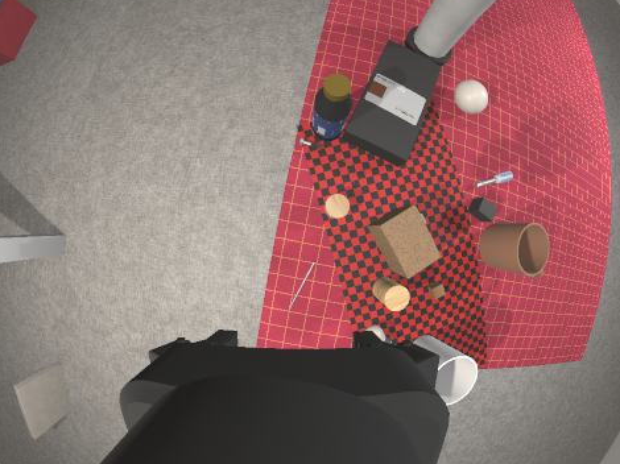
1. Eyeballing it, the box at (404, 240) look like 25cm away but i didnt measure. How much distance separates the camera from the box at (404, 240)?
~34cm
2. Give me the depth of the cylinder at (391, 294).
~35cm
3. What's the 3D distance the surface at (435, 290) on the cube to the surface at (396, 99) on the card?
~30cm
